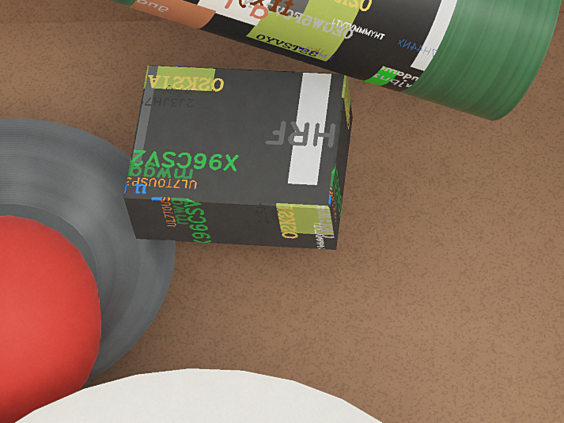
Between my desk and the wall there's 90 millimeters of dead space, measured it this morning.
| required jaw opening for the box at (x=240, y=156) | 82 millimeters |
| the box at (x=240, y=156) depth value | 866 millimeters |
